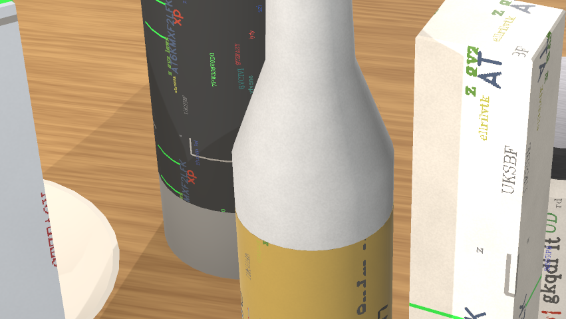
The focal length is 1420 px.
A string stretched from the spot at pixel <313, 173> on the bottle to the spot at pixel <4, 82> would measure 19.7 centimetres.
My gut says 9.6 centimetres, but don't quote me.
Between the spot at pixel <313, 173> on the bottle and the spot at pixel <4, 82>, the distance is 19.7 centimetres.
